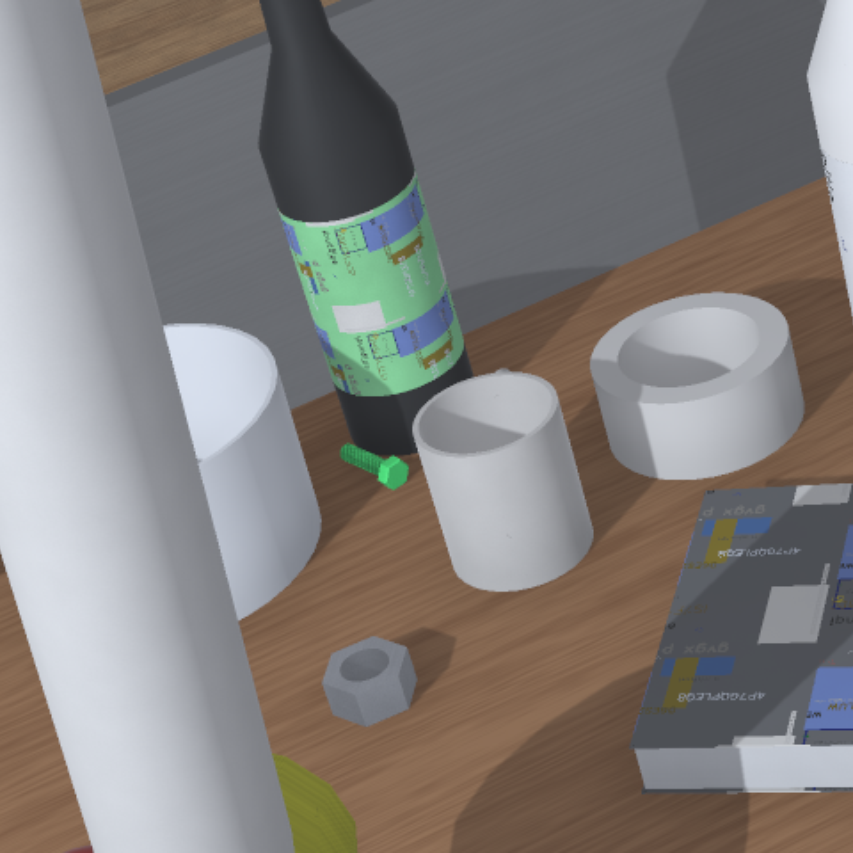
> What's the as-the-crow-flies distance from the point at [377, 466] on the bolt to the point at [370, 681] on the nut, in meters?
0.2 m
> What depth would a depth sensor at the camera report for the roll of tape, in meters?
1.34 m
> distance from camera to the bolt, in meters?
1.42 m
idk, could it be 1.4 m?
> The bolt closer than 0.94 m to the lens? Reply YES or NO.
NO
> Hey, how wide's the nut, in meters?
0.04 m
